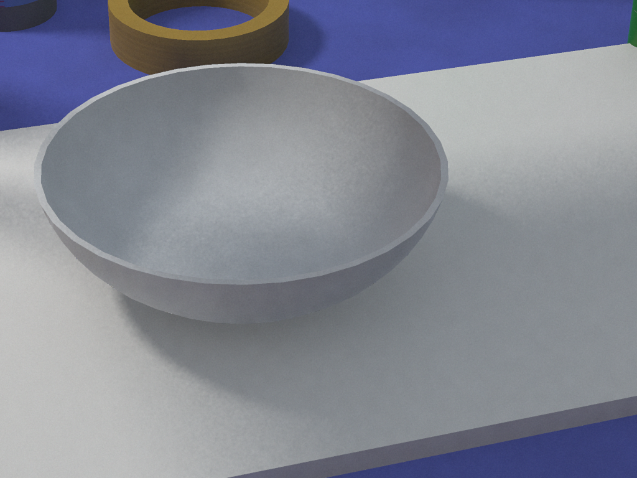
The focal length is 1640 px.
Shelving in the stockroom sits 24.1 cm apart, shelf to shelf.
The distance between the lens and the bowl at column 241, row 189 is 73.9 cm.
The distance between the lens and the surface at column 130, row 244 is 70.1 cm.
